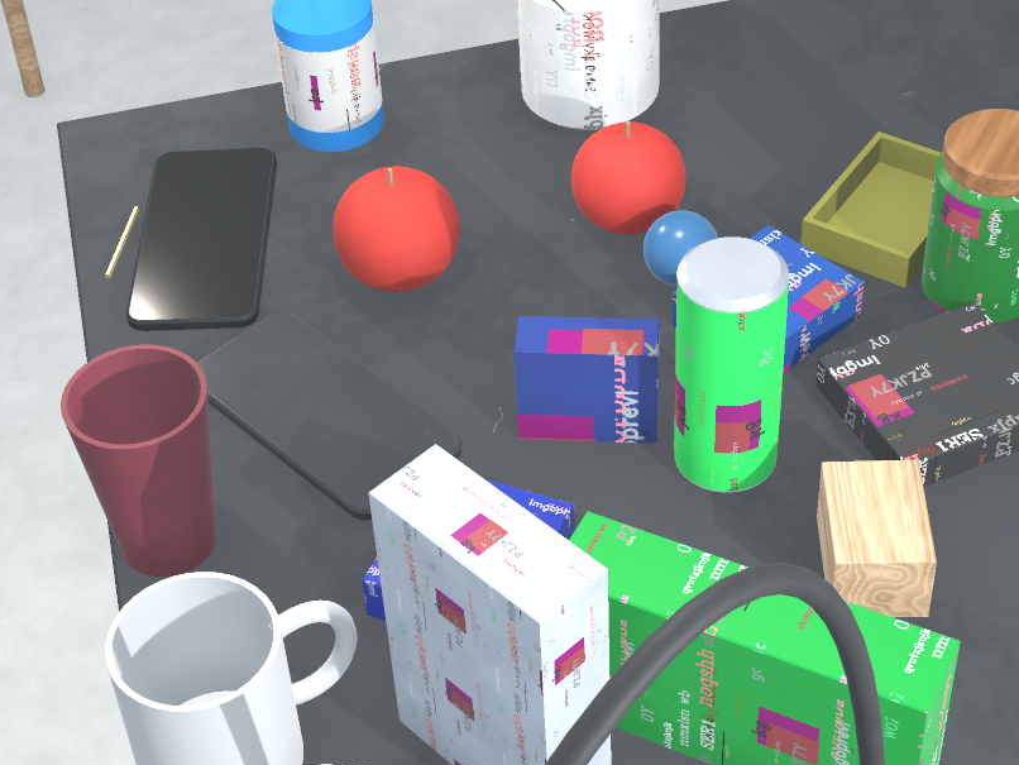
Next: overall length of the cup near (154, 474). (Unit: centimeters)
11.8 cm

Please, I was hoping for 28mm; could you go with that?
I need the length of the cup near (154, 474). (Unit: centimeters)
11.8 cm

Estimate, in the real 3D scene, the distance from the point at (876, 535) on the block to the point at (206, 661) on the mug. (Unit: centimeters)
32.3 cm

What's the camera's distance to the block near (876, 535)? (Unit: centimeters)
99.1 cm

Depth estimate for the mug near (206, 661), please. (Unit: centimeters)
98.6 cm

